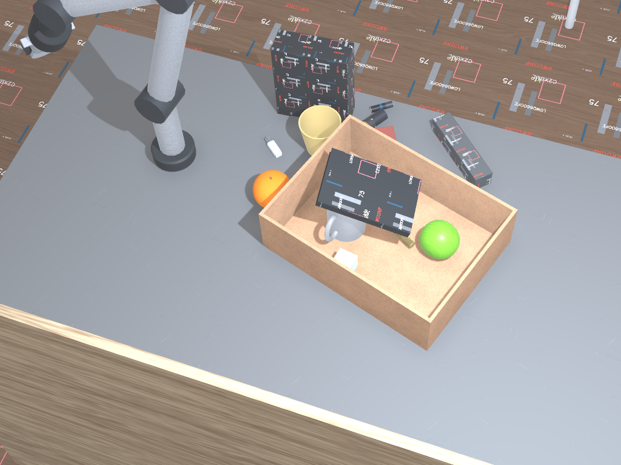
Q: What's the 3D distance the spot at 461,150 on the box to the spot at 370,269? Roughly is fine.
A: 33 cm
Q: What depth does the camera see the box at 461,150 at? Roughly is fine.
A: 219 cm
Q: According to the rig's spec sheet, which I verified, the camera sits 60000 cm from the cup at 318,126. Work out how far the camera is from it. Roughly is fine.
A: 60000 cm can't be right. It looks like about 225 cm.
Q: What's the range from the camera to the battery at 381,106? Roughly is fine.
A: 230 cm
